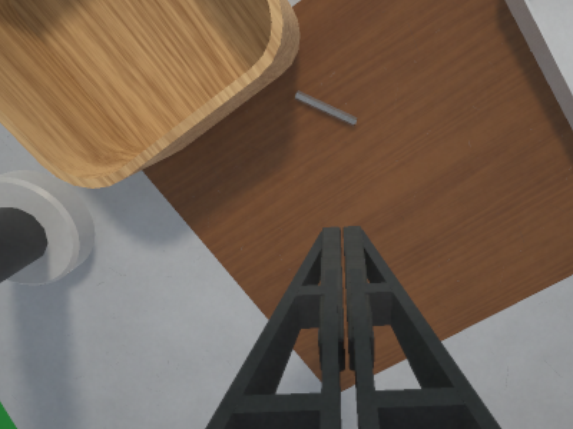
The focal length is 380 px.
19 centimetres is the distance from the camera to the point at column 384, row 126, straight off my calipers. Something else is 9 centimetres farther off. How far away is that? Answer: 28 centimetres
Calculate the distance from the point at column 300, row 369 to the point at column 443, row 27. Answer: about 22.3 centimetres
